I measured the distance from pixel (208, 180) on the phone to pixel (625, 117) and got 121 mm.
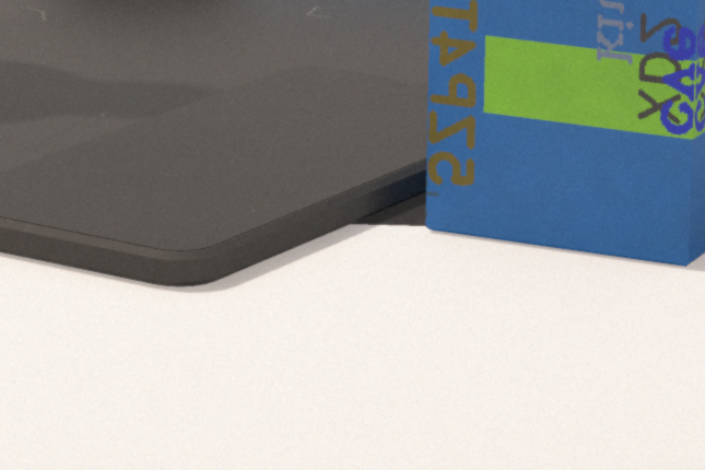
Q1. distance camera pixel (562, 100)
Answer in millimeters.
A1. around 1205 mm

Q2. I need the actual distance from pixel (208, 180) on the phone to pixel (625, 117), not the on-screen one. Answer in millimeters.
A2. 121 mm

